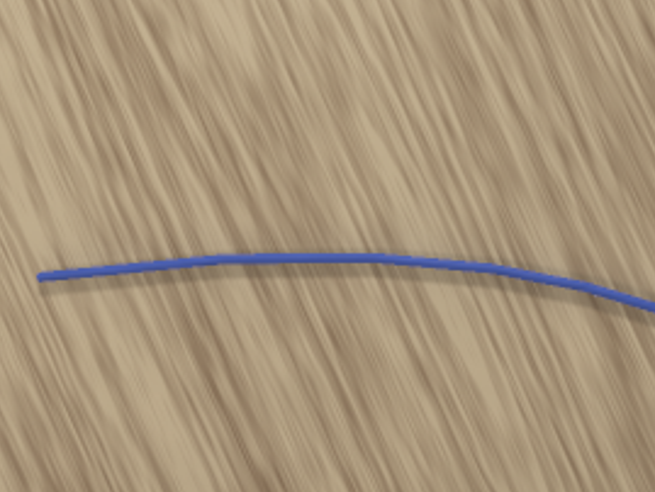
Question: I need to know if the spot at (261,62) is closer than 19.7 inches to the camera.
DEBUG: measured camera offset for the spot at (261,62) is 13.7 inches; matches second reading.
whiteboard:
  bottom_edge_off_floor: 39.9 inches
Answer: Yes

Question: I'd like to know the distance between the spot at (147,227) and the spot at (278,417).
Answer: 3.5 inches

